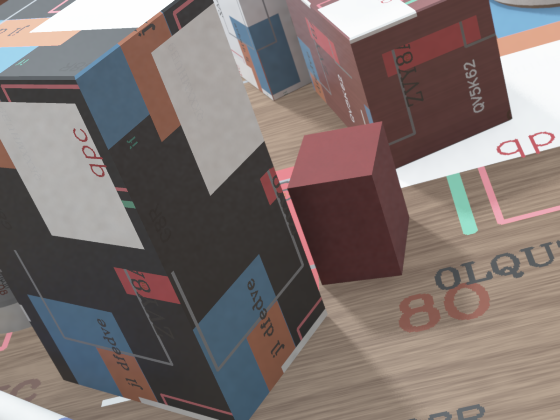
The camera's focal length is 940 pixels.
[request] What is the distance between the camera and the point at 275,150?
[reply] 510mm.
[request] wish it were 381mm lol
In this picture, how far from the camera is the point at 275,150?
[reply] 510mm.
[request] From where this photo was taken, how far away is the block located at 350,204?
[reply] 369mm.
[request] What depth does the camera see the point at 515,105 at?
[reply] 471mm.
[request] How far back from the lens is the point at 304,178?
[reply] 373mm.
